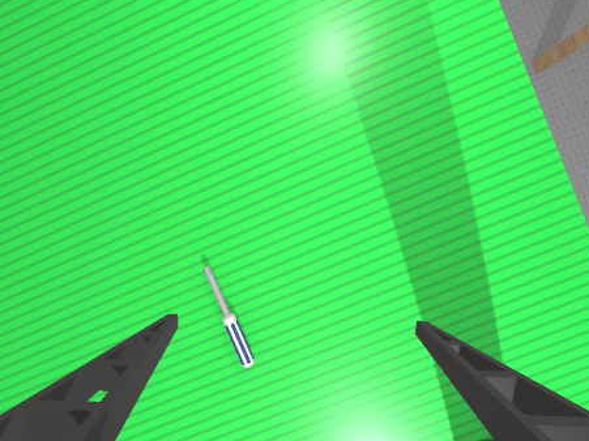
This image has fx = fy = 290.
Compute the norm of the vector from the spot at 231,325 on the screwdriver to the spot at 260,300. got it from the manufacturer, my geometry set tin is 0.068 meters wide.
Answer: It comes to 0.042 meters.
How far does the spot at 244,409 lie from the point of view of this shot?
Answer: I'd say 0.318 meters.
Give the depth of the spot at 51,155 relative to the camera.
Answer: About 0.321 meters.
